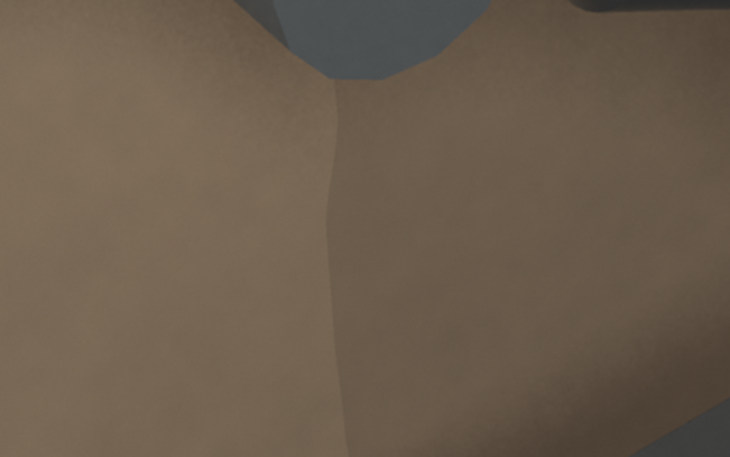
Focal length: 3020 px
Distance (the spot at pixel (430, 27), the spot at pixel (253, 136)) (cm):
49
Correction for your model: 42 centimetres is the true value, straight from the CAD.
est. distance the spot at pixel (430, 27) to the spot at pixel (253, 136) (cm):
42
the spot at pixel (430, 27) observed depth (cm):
57
